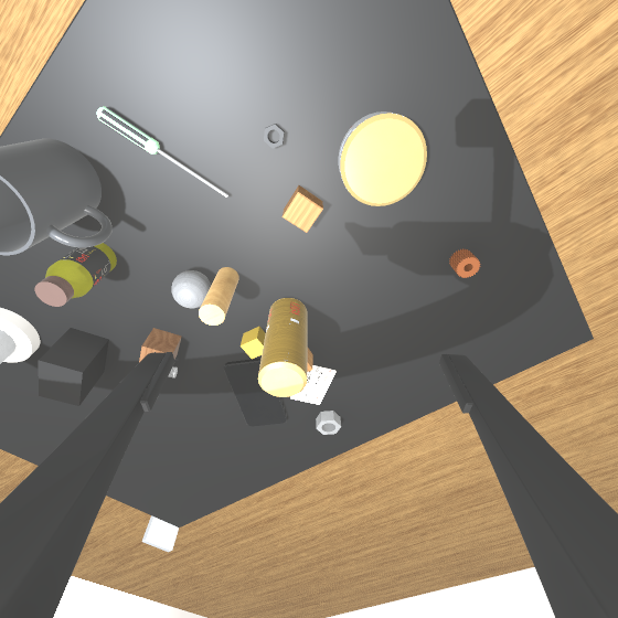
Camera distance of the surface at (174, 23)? about 28.9 centimeters
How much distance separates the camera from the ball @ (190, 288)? about 39 centimeters
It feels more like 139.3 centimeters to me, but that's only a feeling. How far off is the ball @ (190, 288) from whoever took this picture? about 39 centimeters
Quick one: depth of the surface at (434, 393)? about 55.5 centimeters
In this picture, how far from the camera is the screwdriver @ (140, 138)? about 32.7 centimeters
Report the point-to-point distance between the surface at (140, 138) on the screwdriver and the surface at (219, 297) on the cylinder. about 17.5 centimeters
